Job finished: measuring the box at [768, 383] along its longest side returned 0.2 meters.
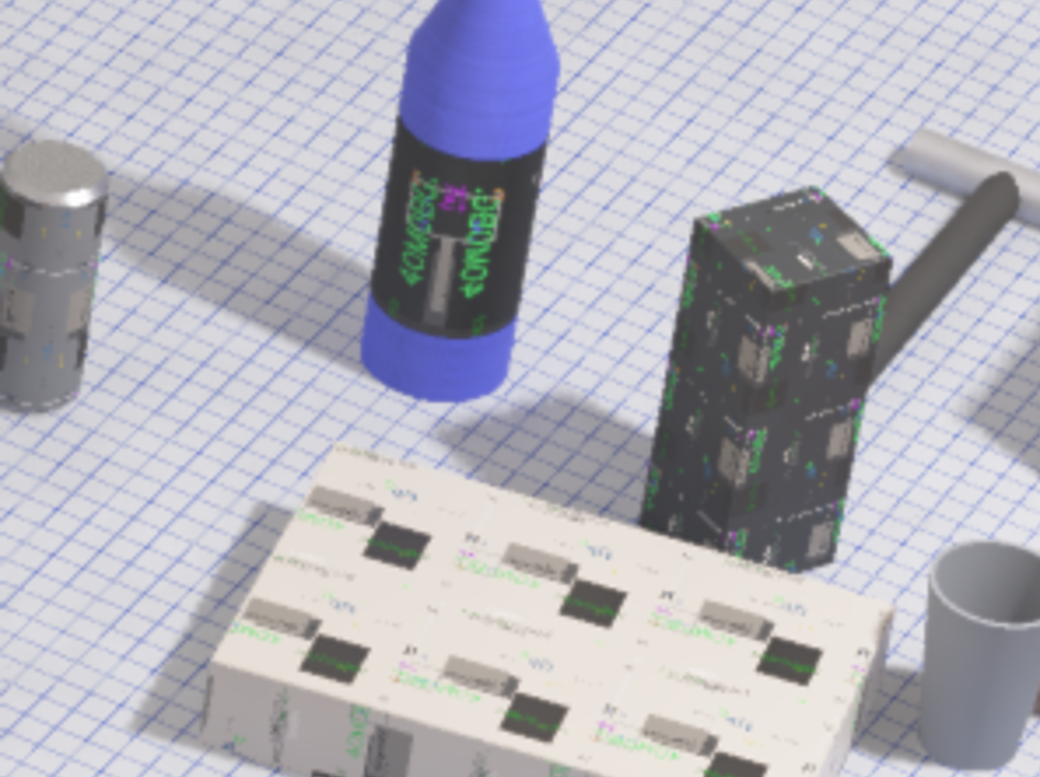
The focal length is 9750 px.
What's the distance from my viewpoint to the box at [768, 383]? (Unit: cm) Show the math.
Actual size = 20.0 cm (from the question)
Edge pixels: (734, 555), (802, 190)
Size in pixels = √((802 − 734)² + (555 − 190)²) = 371 px
Depth = focal length × actual size / size in pixels = 9750 × 20.0 / 371 = 525.6 cm
